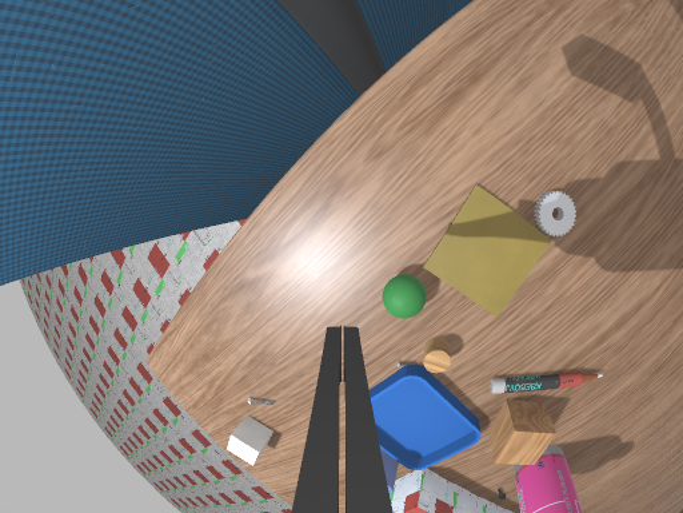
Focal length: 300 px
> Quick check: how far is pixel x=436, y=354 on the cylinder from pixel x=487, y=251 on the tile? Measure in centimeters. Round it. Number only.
10
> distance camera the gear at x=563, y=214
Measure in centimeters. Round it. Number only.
19
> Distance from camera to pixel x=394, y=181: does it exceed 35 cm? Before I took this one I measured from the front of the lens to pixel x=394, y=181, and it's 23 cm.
No
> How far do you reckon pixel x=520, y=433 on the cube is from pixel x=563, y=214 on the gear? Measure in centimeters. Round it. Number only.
19
